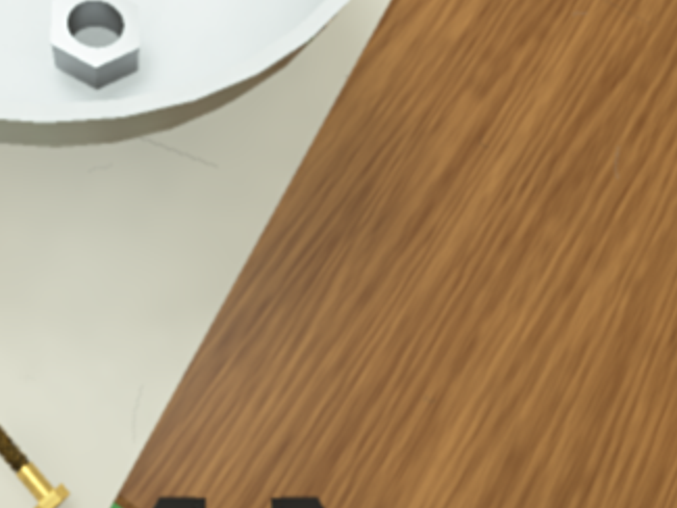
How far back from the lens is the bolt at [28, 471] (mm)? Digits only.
125

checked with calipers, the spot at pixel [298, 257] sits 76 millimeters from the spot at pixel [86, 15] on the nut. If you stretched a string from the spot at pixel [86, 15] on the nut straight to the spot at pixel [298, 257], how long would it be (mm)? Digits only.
76

